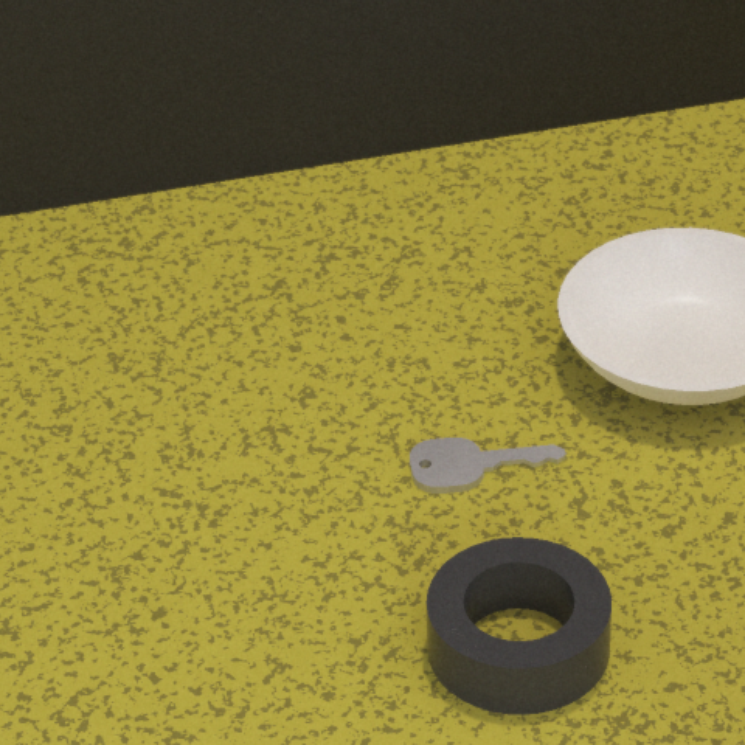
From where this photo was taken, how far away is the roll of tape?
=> The camera is 79.5cm from the roll of tape.
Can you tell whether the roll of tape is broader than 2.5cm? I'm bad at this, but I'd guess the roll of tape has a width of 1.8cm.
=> Yes
